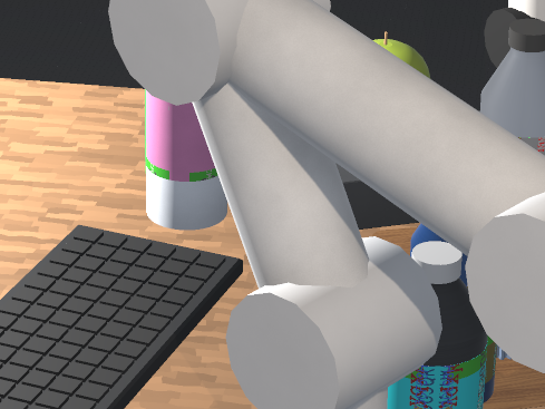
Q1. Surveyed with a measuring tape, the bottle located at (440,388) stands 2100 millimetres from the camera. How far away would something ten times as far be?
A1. 21000 millimetres

